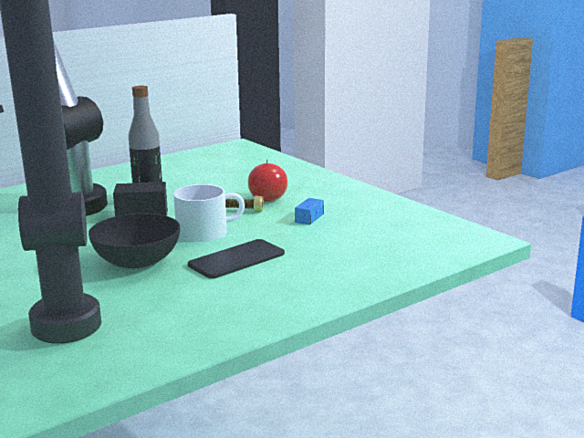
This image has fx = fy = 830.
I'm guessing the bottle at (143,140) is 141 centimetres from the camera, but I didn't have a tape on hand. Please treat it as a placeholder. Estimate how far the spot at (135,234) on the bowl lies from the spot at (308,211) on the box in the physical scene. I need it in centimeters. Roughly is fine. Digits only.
32
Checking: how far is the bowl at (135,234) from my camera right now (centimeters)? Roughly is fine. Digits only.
144
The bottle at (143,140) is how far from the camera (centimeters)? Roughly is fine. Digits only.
159
